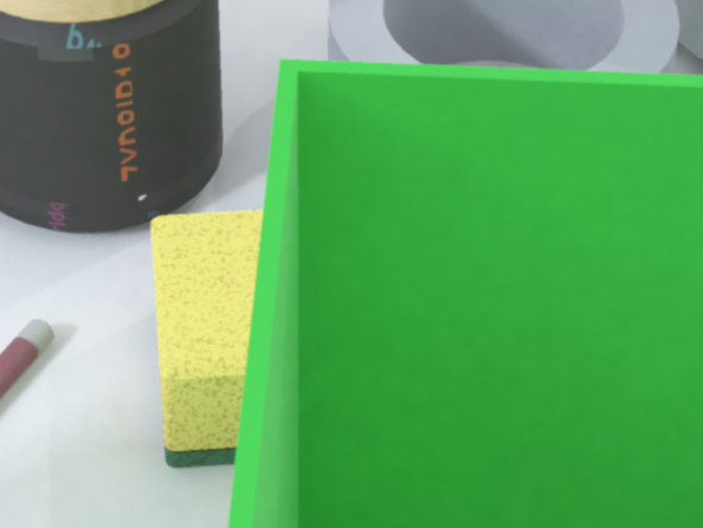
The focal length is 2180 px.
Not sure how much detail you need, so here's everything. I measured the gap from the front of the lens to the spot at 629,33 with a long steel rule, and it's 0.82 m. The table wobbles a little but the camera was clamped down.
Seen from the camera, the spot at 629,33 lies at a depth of 0.82 m.
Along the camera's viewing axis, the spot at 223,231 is 0.75 m out.
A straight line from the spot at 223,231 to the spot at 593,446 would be 0.17 m long.
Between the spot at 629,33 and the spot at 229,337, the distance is 0.21 m.
